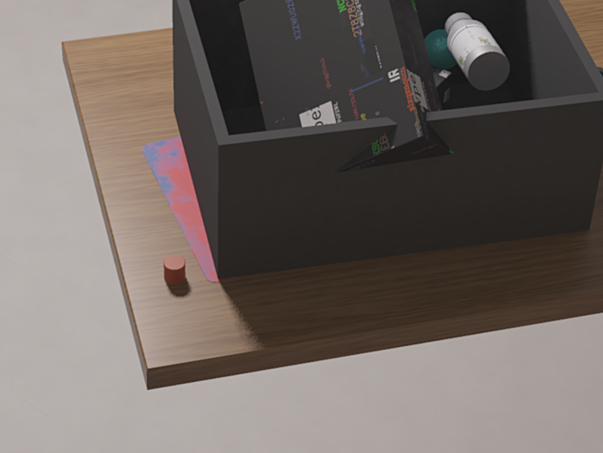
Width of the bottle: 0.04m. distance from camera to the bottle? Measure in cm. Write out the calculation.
Real size = 4.0 cm (from the question)
Endpoints: (457, 62), (493, 39)
Apparent size = √((493 - 457)² + (62 - 39)²) = 43 px
Focal length ≈ 1750 px
Distance from the camera = focal length × real size / apparent size = 1750 × 4.0 / 43 = 162.8 cm
